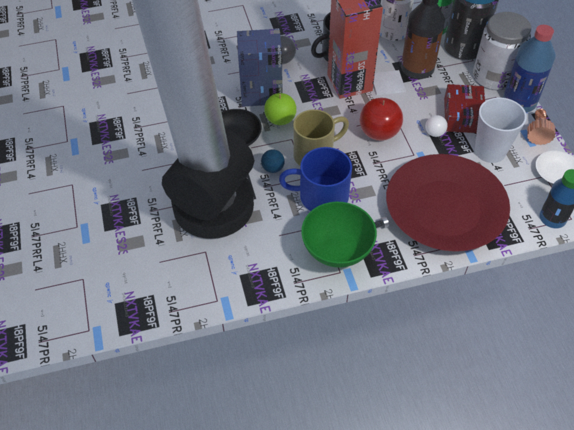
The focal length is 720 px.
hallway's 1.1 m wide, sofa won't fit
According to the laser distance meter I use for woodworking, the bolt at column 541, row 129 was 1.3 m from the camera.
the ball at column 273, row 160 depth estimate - 1.27 m.
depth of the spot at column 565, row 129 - 2.18 m.
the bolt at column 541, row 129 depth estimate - 1.3 m.
